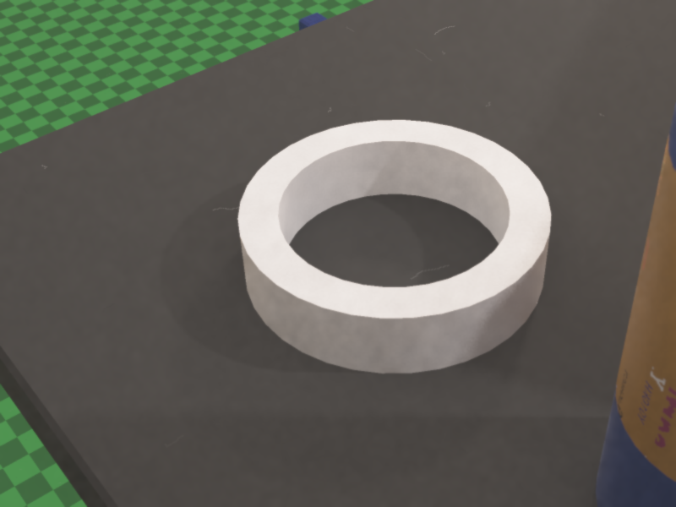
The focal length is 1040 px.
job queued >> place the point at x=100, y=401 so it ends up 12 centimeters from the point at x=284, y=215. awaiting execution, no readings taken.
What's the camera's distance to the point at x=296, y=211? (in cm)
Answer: 36.8
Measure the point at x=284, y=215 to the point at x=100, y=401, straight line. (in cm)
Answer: 8.8
